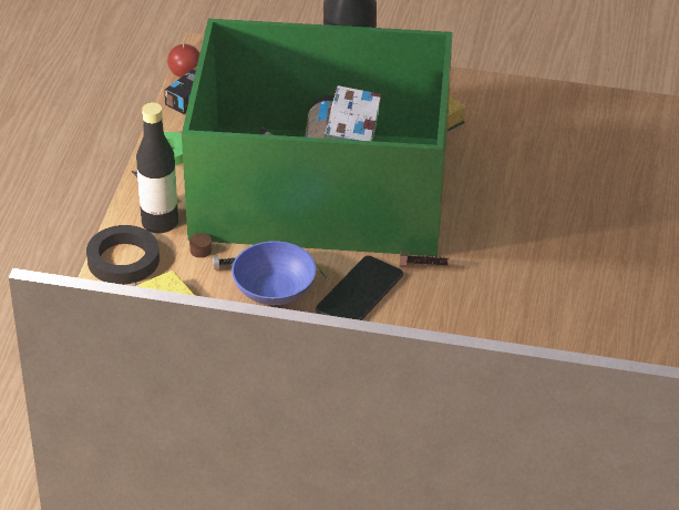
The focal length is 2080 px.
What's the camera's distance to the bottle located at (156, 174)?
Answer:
10.7 ft.
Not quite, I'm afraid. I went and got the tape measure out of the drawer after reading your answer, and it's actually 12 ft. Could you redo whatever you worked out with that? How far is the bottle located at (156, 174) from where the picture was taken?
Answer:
12 ft.
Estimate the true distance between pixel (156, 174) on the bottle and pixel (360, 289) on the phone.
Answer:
1.4 ft.
